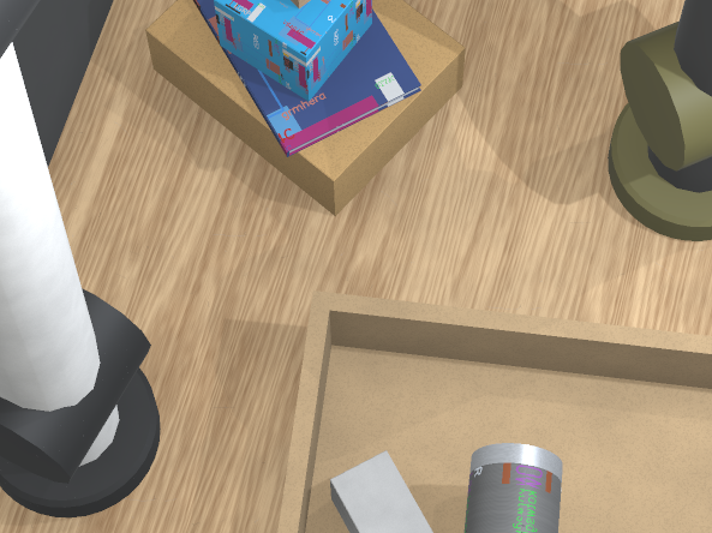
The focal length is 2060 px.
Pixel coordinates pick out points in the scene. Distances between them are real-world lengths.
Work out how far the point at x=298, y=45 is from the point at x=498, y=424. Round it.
32 cm

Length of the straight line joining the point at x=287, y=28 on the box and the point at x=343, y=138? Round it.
10 cm

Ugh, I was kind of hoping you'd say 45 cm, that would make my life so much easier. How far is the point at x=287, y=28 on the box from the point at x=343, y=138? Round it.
10 cm

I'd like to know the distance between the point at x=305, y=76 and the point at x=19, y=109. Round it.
53 cm

